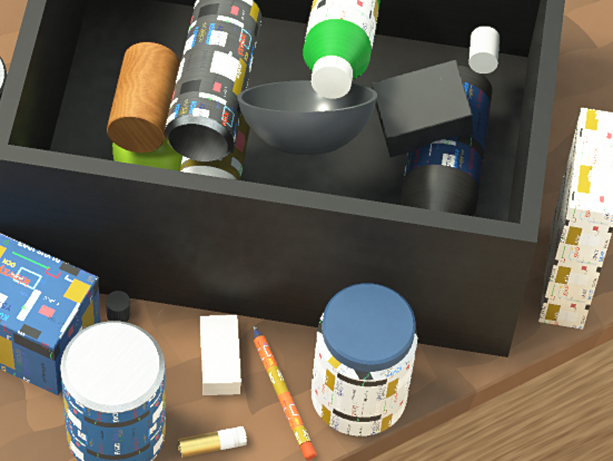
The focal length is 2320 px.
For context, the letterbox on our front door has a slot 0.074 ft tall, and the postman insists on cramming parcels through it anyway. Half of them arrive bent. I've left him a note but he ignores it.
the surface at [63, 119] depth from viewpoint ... 6.2 ft
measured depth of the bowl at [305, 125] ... 5.5 ft
